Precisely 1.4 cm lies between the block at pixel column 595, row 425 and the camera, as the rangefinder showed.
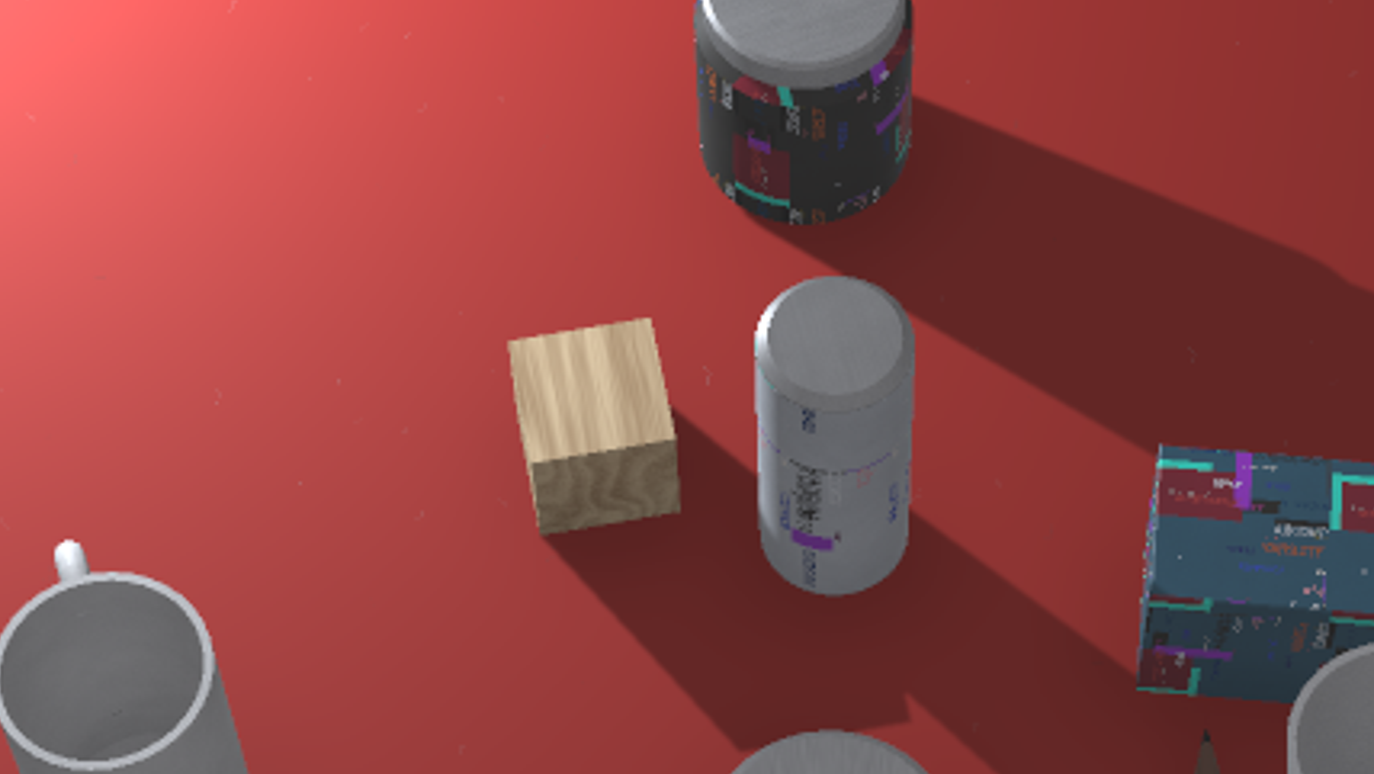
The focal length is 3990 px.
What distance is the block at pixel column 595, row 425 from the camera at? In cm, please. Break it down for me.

1.4 cm can't be right, so I'll go by the picture.
Actual size ≈ 5.2 cm
Edge pixels: (525, 438), (670, 413)
Apparent size = √((670 - 525)² + (438 - 413)²) = 147 px
Distance from the camera = focal length · actual size / apparent size = 3990 · 5.2 / 147 = 141.1 cm
